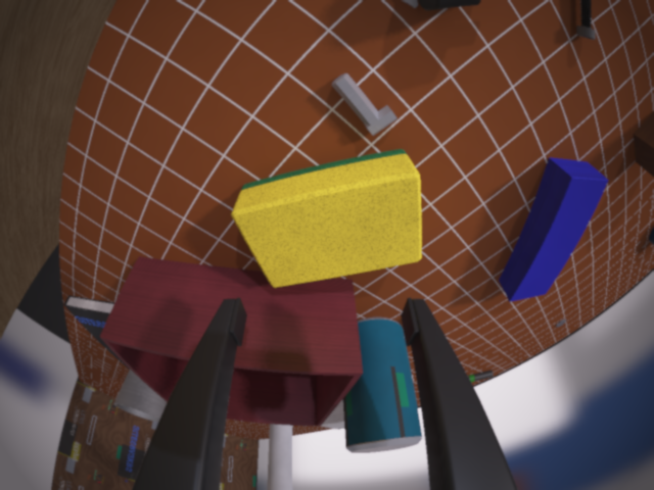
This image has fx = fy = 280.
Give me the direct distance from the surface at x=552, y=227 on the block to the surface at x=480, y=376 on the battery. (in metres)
0.373 m
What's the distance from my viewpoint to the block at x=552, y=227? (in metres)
It's about 0.151 m away.
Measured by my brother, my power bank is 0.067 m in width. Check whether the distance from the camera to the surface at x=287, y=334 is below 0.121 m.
no
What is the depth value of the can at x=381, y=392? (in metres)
0.199 m or so.
